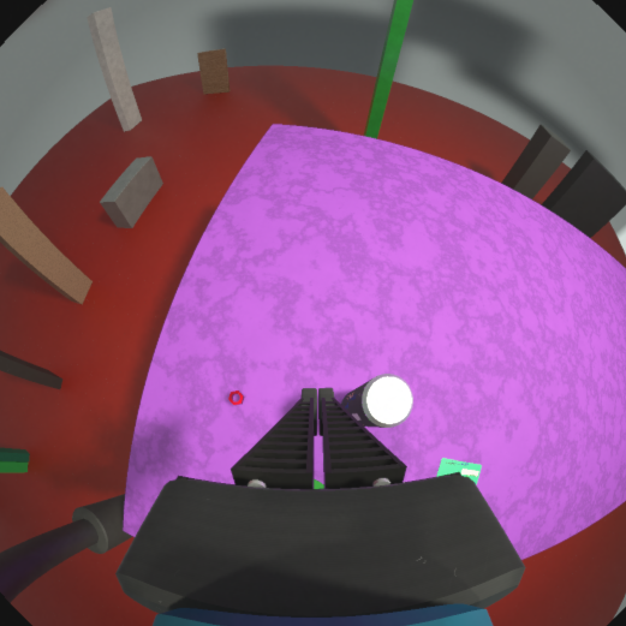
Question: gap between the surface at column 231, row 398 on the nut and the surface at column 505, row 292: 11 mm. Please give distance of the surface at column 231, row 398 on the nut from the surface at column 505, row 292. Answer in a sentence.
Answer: I think there's been a mix-up: it looks like 562 mm, not 11 mm.

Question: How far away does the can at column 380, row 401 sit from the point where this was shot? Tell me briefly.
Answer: Looks like 228 mm.

